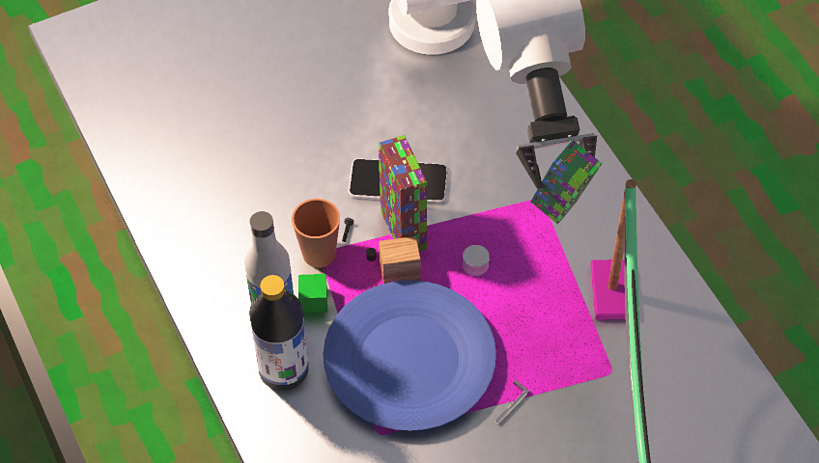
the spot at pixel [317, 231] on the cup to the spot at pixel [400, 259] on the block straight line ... 0.14m
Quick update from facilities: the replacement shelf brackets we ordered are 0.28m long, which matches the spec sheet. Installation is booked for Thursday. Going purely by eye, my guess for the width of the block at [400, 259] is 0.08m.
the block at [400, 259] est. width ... 0.05m
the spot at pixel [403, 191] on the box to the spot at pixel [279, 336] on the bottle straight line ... 0.27m
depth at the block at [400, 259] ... 2.32m
